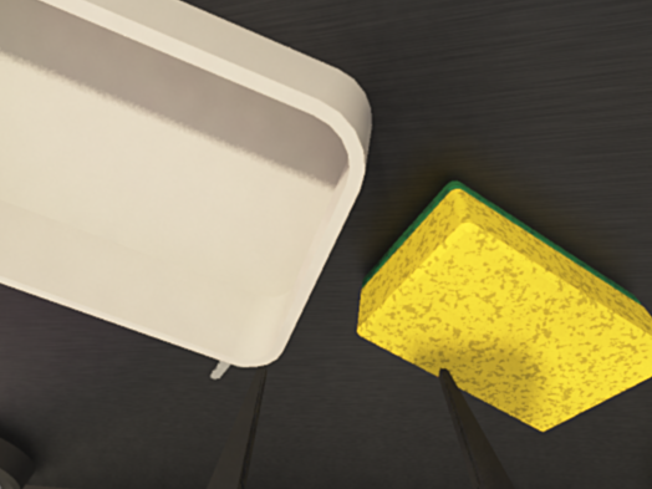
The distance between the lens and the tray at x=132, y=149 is 15.2 centimeters.
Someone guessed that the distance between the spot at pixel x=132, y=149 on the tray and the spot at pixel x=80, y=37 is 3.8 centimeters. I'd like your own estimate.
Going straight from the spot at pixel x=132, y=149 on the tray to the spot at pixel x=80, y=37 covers 4 centimeters.
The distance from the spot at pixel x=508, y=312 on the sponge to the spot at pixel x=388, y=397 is 11.5 centimeters.
